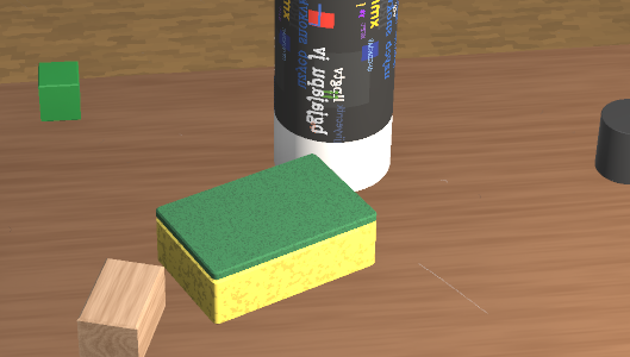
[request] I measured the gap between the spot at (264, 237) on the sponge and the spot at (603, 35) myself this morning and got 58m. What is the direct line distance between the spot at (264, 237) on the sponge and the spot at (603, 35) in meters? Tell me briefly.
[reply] It looks closer to 1.66m, so I'd double-check that 58m.
